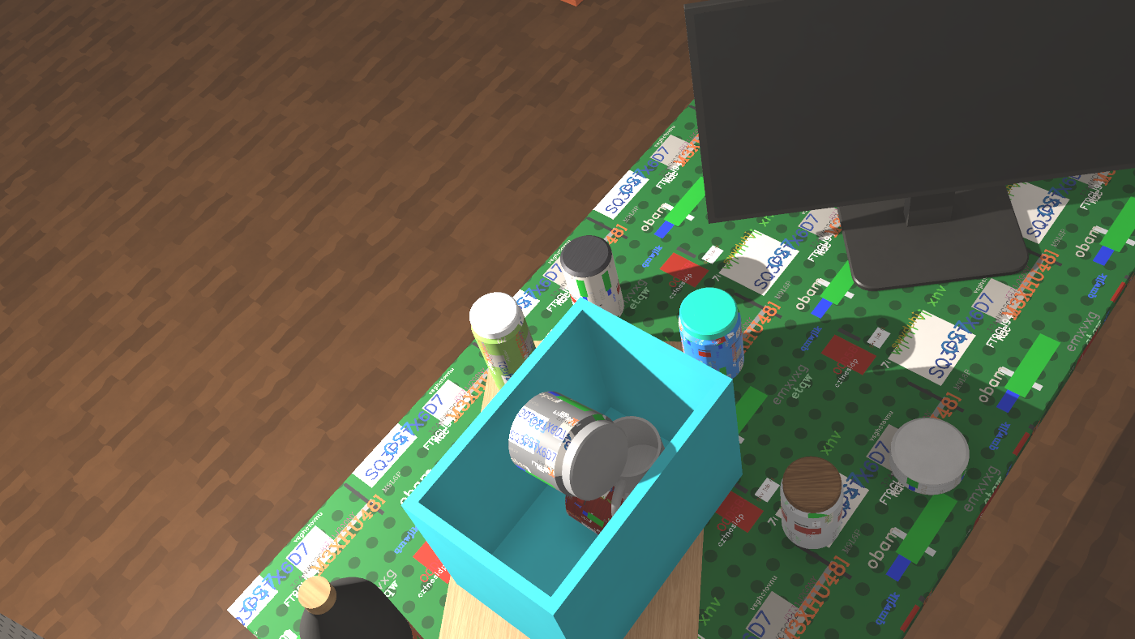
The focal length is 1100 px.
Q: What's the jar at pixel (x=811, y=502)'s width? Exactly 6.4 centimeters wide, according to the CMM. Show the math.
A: Actual span ~ 6.4 cm (from the question)
No estimate is needed, so the answer is 6.4 cm.
